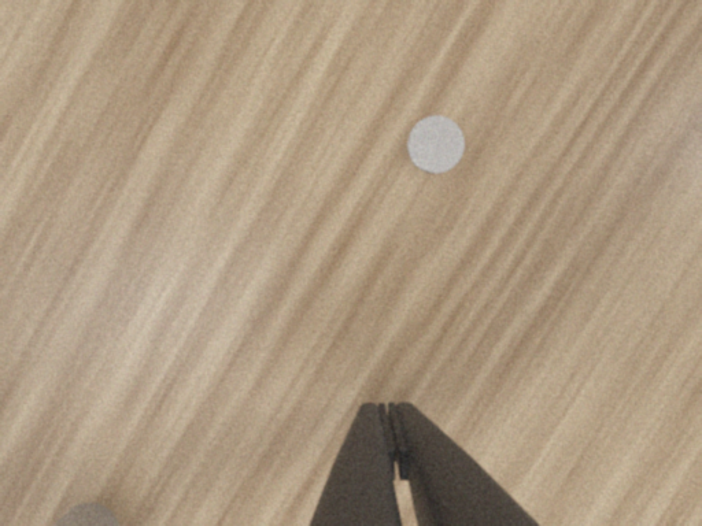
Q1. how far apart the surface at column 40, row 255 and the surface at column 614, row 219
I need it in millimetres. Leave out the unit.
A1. 192

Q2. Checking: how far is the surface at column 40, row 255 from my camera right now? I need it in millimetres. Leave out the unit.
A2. 114

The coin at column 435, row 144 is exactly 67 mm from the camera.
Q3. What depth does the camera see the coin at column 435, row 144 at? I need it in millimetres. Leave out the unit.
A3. 67

